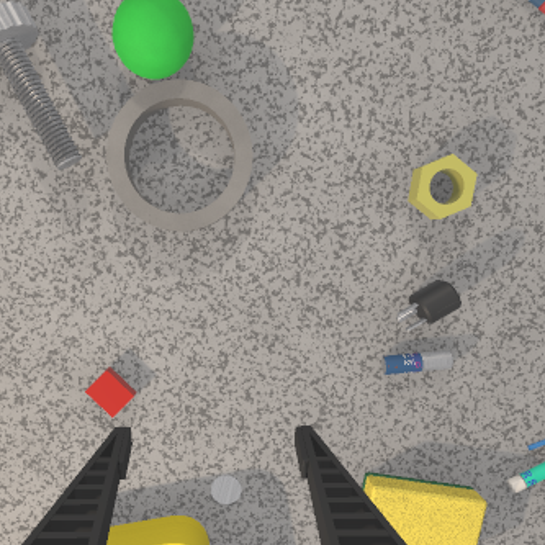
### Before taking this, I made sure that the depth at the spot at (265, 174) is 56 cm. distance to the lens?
56 cm

